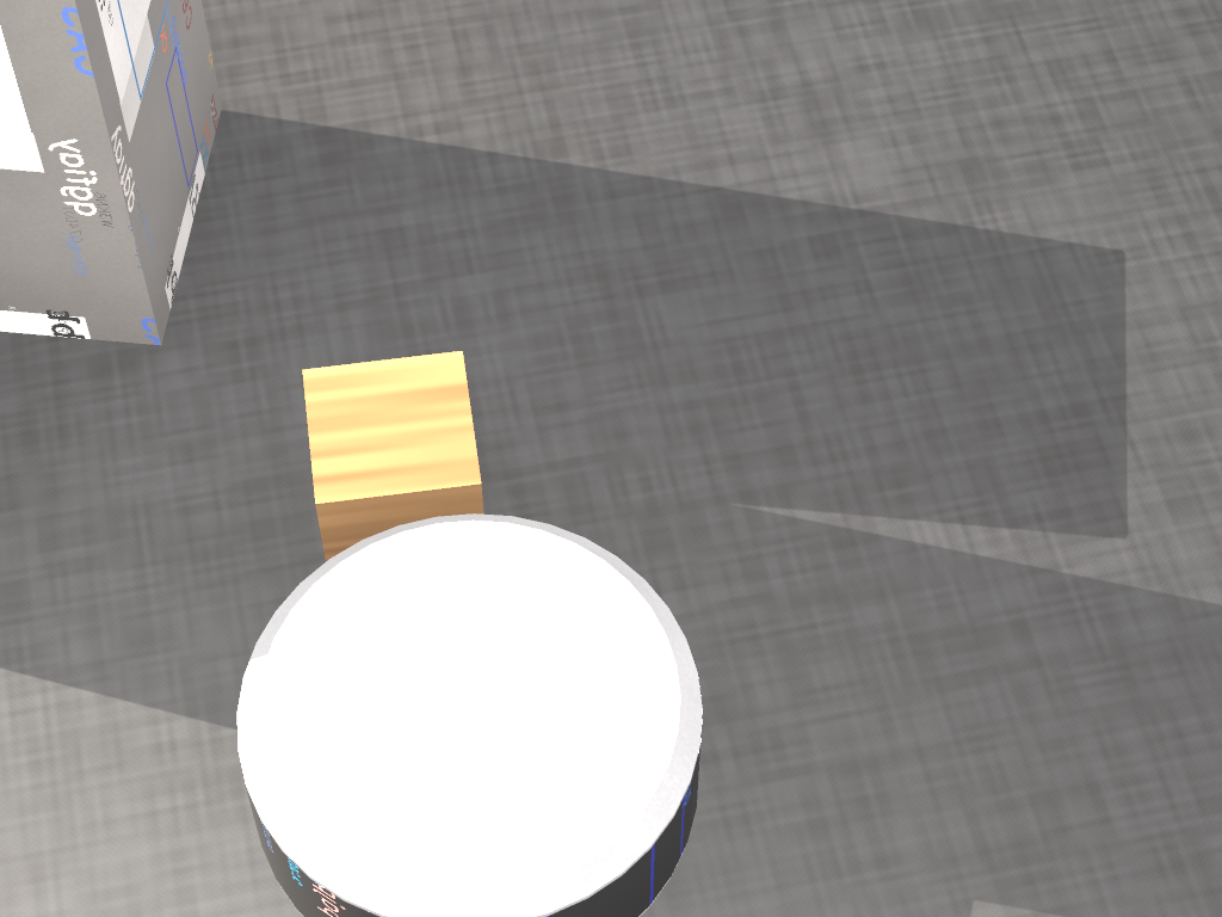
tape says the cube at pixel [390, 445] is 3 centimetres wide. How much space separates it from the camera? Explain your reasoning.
True size = 3.0 cm (your figure)
Opposite edges: (312, 465), (475, 445)
Size in pixels = sqrt((475 - 312)^2 + (465 - 445)^2) = 164 px
Focal length: about 2520 px
Depth = focal length * true size / size in pixels = 2520 * 3.0 / 164 = 46.1 cm
